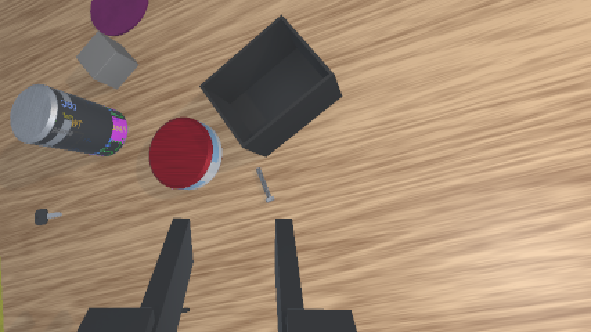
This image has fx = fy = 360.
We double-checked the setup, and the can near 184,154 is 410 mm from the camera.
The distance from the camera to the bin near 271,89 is 428 mm.
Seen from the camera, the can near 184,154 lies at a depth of 410 mm.
